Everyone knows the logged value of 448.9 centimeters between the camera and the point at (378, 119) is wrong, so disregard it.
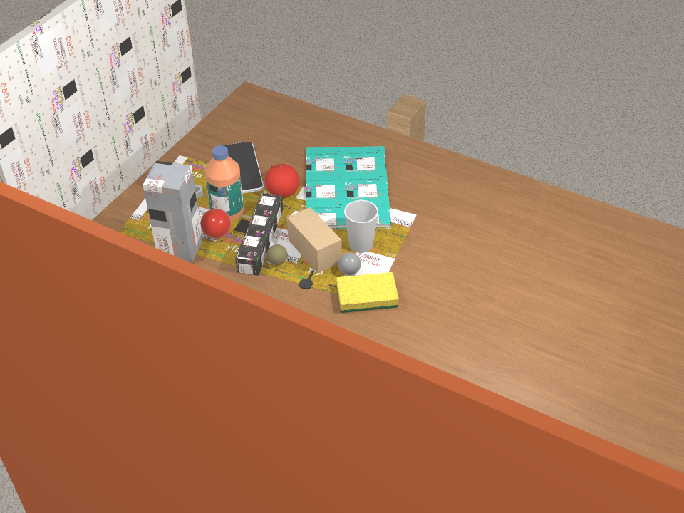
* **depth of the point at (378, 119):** 372.6 centimeters.
